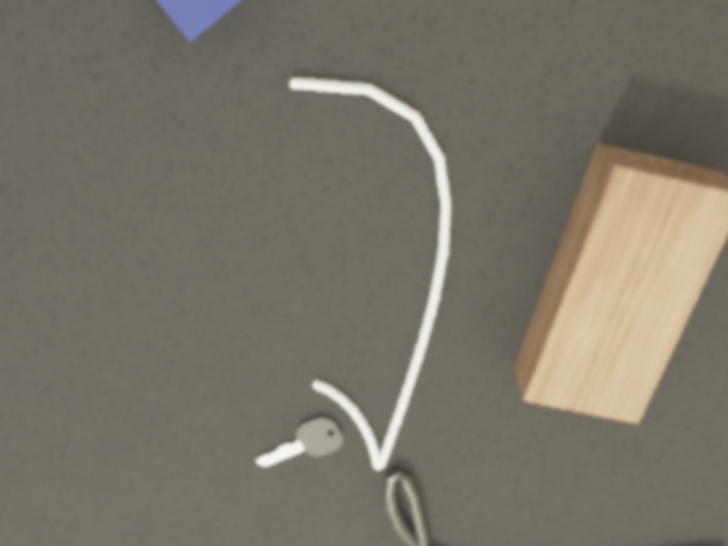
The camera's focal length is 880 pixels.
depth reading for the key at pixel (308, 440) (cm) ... 43
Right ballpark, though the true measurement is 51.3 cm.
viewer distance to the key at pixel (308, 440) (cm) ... 51.3
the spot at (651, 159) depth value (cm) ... 43.9
